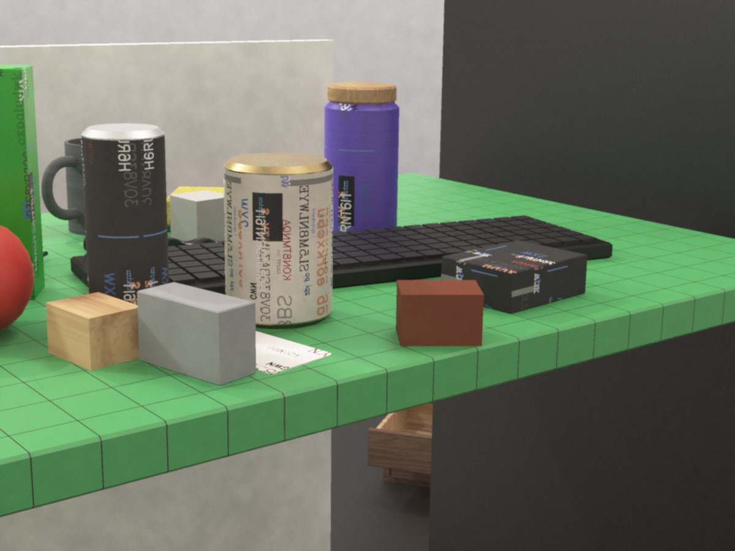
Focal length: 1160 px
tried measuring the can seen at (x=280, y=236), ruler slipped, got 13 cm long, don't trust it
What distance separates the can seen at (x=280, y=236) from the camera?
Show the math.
Actual span ≈ 12.1 cm
Endpoints: (278, 153), (278, 329)
Apparent span = 329 − 153 = 176 px
Distance from the camera = focal length × actual span ÷ apparent span = 1160 × 12.1 ÷ 176 = 79.8 cm
